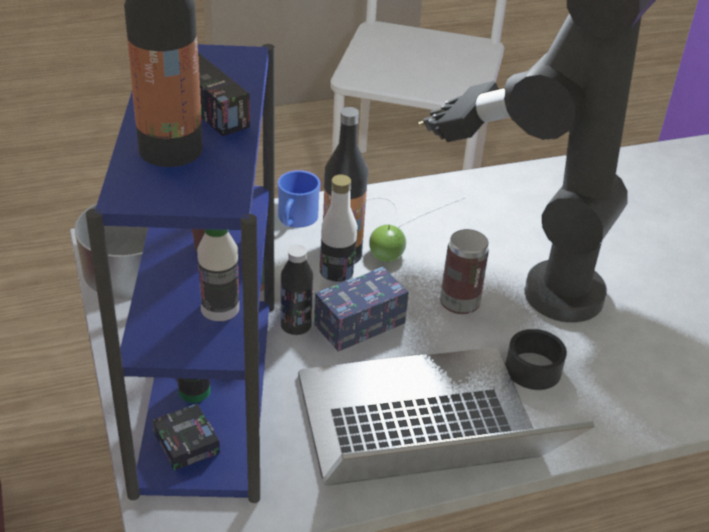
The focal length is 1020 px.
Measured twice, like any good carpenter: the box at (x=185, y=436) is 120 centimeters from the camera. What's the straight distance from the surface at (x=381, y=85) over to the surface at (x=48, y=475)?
109.6 centimeters

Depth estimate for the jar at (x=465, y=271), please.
139 centimeters.

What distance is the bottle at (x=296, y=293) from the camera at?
It's 134.8 centimeters away.

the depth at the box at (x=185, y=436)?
The depth is 120 centimeters.

